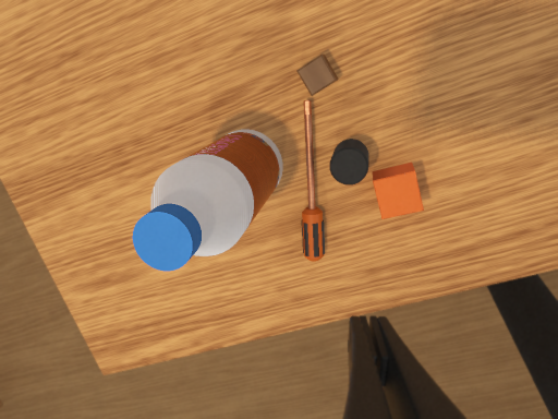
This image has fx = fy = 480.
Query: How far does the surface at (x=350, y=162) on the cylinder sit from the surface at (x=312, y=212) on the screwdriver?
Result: ~57 mm
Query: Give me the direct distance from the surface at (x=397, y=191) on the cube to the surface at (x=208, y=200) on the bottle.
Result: ~147 mm
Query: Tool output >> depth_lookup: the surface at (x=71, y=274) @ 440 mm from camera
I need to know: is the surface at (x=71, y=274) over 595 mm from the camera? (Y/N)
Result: N
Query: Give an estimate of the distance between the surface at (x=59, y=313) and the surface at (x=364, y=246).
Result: ~1146 mm
